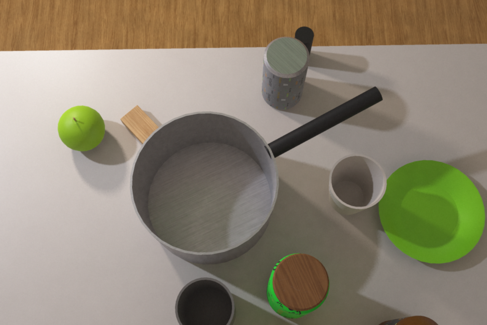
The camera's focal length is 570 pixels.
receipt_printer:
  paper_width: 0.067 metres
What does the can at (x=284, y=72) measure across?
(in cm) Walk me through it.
Depth: about 82.1 cm
Endpoints: (263, 68), (305, 77)
Size in pixels = sqrt((305 - 263)^2 + (77 - 68)^2) = 43 px
Actual size = depth * size in pixels / focal length = 82.1 * 43 / 570 = 6.2 cm
